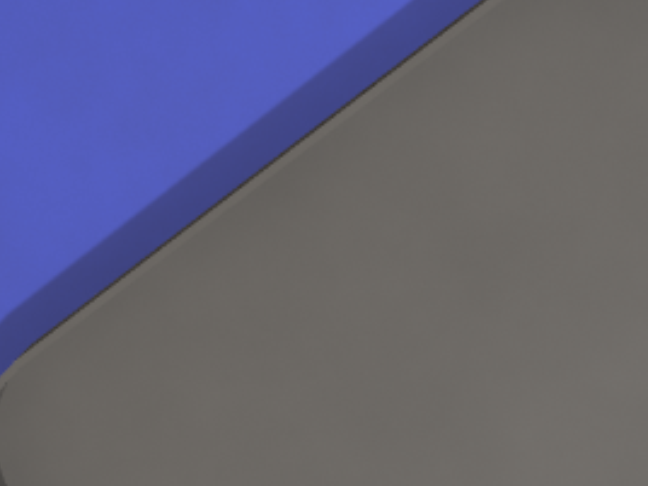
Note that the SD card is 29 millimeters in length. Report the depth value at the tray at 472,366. The depth of the tray at 472,366 is 284 millimeters.
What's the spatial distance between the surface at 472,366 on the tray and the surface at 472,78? From the surface at 472,366 on the tray to the surface at 472,78 it is 72 millimeters.
